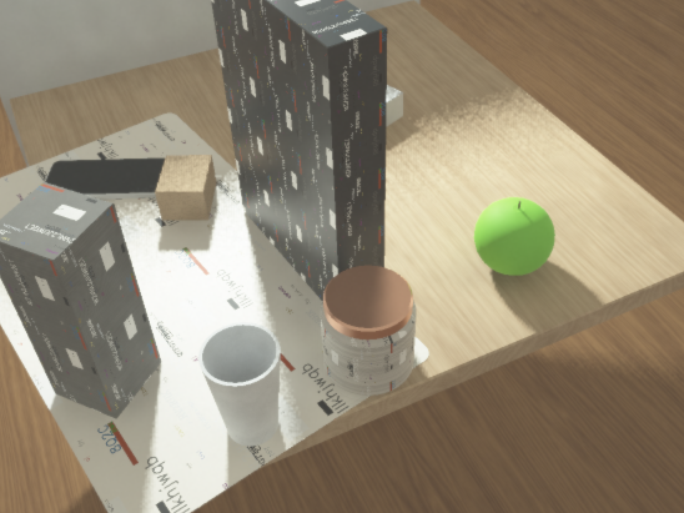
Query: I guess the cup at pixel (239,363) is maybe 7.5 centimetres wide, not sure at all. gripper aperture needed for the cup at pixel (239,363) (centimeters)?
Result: That'd be about 5.8 centimetres.
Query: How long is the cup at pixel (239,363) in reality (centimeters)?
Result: Around 11 centimetres, longest side.
